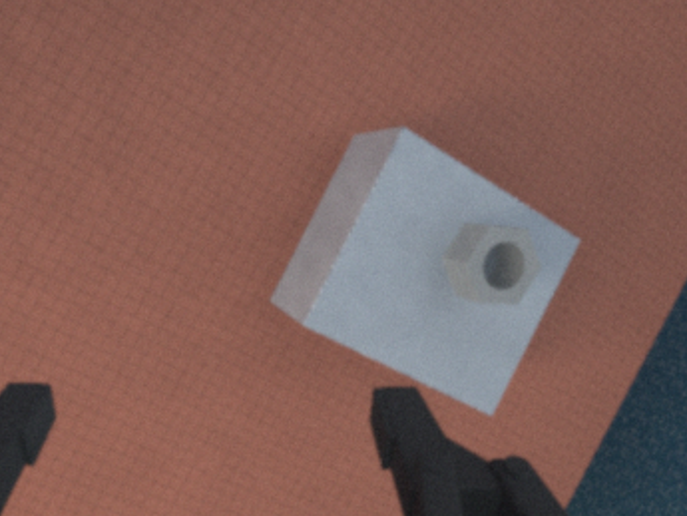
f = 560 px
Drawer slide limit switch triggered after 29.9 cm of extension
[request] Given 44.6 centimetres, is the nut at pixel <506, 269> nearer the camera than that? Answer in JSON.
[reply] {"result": true}
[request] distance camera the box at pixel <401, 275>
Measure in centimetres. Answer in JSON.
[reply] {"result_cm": 29.5}
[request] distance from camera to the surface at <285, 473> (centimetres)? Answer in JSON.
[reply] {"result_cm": 34.9}
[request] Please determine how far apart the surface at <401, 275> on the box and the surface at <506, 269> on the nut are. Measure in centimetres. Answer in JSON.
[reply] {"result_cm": 5.7}
